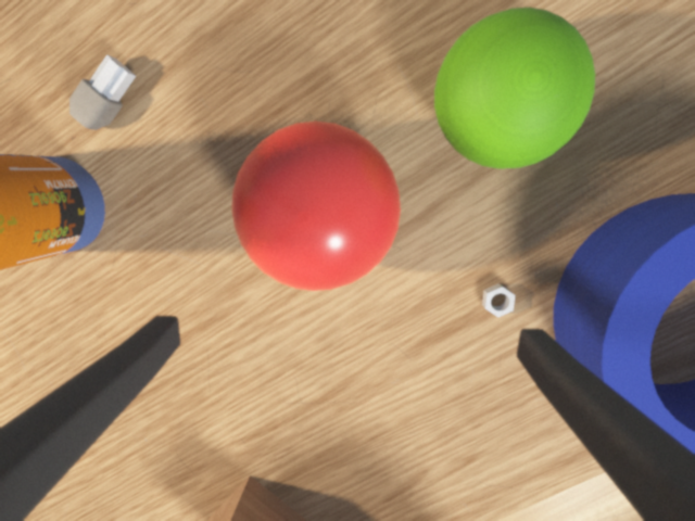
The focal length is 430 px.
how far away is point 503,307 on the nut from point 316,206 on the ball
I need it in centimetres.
11.5 centimetres
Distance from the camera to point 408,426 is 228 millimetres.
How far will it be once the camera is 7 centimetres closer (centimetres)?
15.8 centimetres
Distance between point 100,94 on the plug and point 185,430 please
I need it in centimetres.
17.4 centimetres
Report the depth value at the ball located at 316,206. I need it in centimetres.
14.2 centimetres
